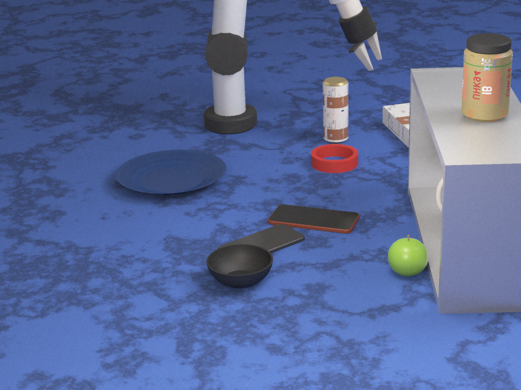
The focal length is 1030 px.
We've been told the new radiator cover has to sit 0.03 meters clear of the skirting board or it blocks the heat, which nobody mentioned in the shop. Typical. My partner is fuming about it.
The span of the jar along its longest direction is 0.14 meters.
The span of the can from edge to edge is 0.05 meters.
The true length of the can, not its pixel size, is 0.14 meters.
